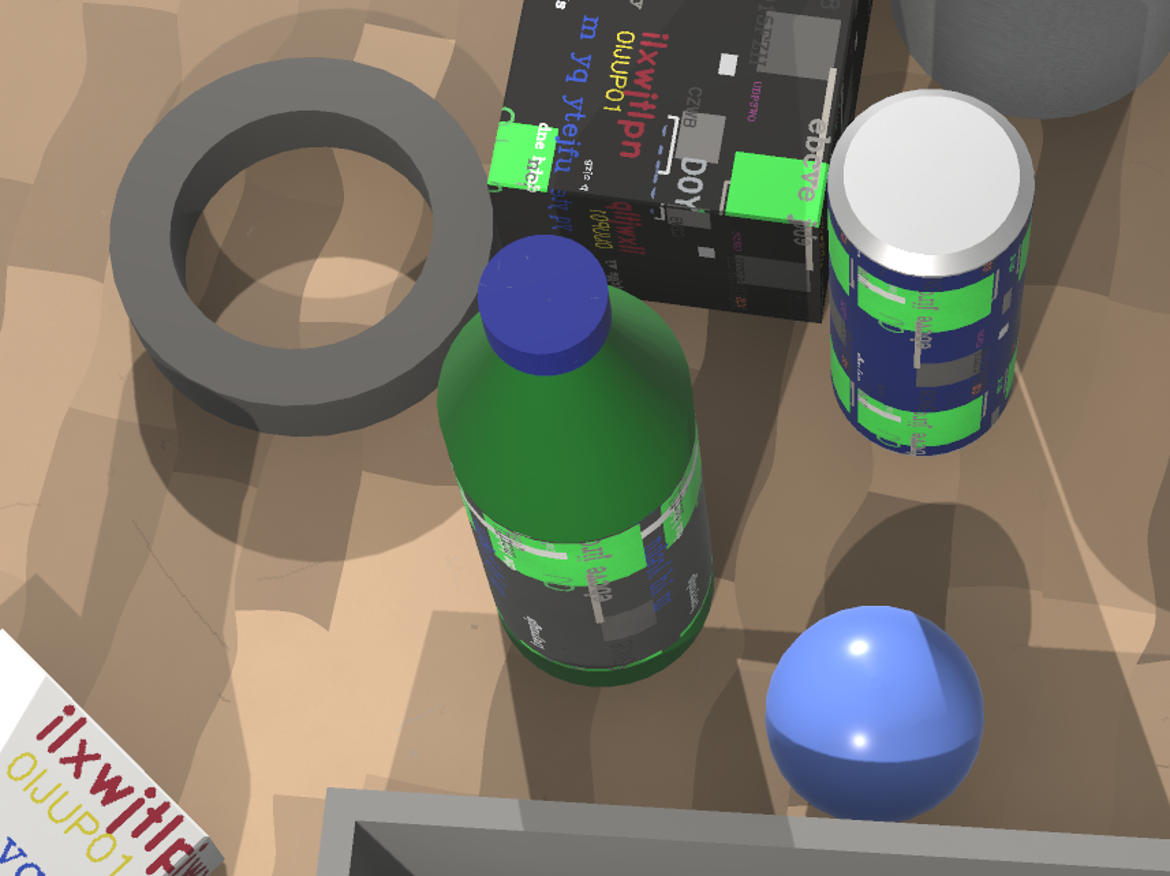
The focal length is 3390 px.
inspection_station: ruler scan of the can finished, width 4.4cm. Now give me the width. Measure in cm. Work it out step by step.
Physical span ~ 4.4 cm (as stated)
So the width is 4.4 cm.
